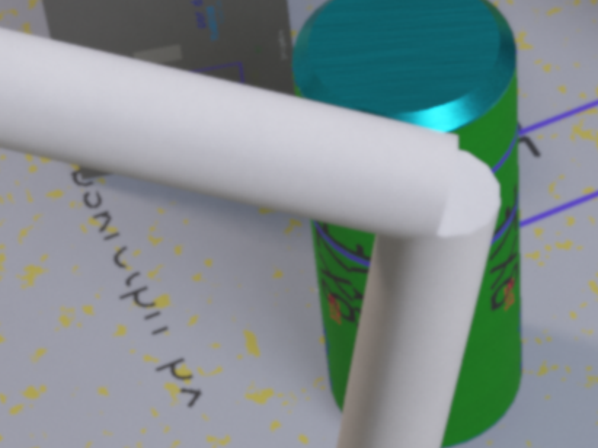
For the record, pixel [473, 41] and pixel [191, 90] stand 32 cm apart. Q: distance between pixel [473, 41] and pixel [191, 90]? 32 cm.
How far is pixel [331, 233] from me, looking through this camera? 58.4 cm.
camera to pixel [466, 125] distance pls 54.5 cm.
